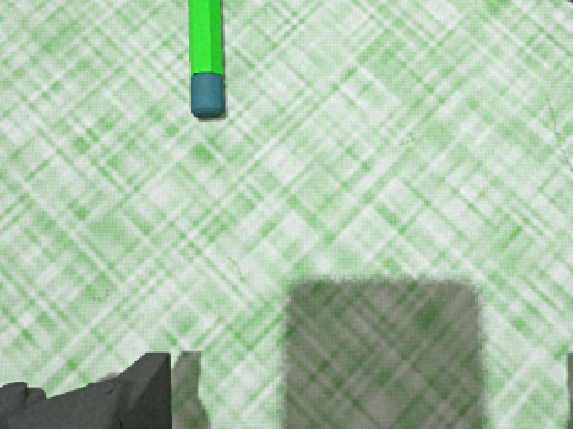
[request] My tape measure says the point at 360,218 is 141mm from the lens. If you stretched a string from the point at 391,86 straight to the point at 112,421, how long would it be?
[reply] approximately 92mm
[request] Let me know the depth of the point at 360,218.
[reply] 141mm
